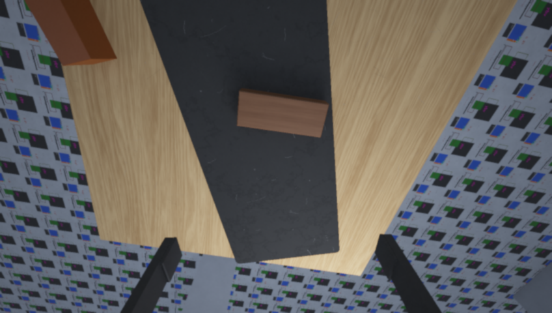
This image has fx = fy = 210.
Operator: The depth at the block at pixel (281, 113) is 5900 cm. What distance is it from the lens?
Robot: Roughly 27 cm. The 5900 cm figure must have the wrong number or unit.
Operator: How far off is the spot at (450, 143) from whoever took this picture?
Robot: 130.2 cm
